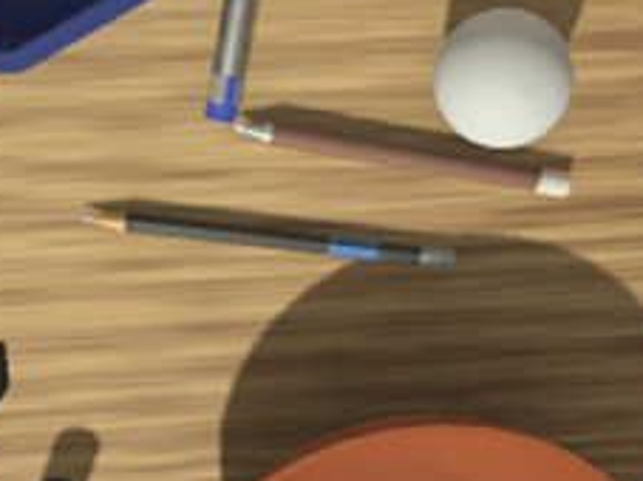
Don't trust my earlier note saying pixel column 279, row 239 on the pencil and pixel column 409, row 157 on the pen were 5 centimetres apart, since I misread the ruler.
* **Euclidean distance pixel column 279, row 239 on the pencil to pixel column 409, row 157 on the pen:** 5.3 centimetres
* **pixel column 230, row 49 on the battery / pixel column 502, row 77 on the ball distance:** 8.4 centimetres
